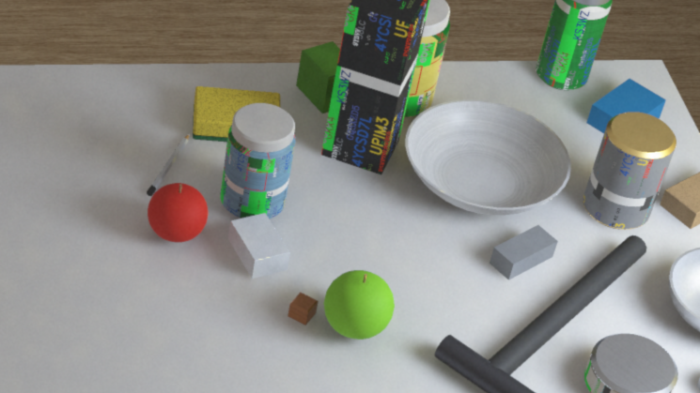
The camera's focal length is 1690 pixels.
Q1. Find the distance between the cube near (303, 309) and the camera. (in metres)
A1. 1.65 metres

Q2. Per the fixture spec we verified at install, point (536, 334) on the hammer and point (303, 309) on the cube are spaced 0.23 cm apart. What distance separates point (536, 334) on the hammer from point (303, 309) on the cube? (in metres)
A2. I think there's been a mix-up: it looks like 0.23 metres, not 0.23 cm.

